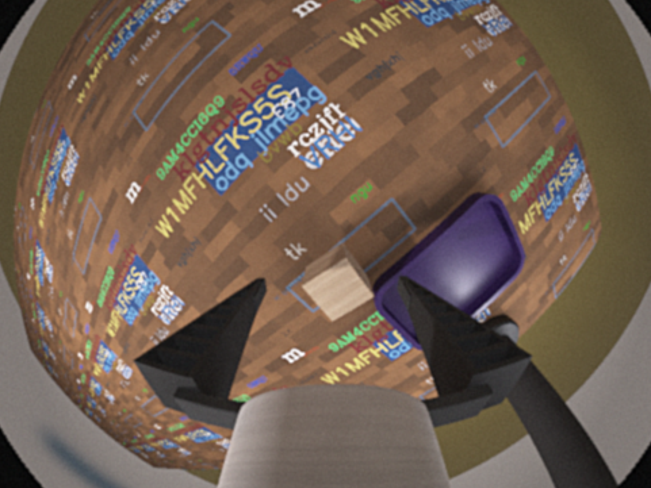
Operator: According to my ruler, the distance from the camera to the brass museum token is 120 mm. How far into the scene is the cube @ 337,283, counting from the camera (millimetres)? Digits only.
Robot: 183
